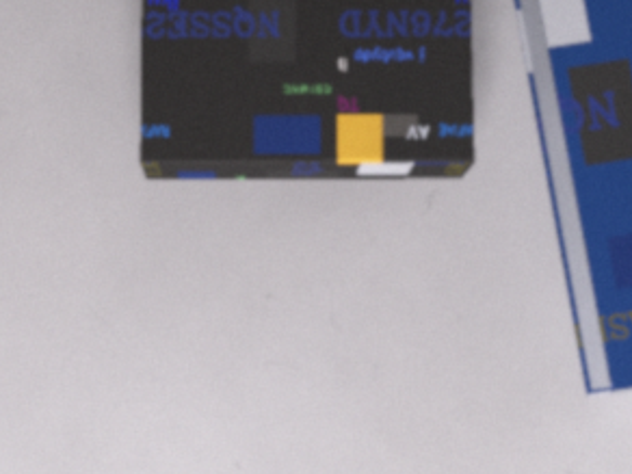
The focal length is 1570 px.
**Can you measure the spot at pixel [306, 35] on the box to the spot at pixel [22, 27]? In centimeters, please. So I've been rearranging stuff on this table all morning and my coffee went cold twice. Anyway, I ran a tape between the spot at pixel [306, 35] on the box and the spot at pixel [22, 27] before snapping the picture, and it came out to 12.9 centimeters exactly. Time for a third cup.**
12.9 centimeters

